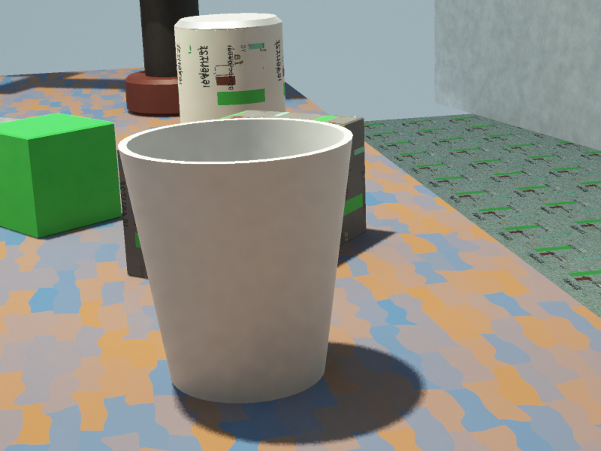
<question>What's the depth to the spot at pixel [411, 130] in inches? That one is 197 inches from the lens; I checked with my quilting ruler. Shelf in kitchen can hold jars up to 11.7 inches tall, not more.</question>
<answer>197 inches</answer>
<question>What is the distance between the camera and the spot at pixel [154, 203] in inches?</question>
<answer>14.9 inches</answer>
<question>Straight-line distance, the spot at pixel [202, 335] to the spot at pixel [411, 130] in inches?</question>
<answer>183.9 inches</answer>
